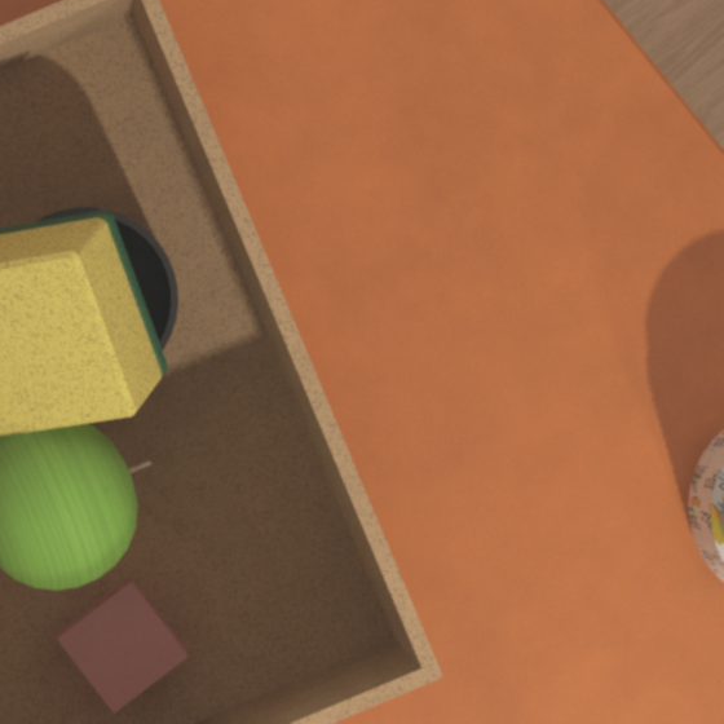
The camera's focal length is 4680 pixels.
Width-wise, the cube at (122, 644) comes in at 4 cm.
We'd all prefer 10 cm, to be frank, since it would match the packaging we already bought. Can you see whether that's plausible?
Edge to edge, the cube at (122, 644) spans 4 cm.
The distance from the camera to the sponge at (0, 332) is 185 cm.
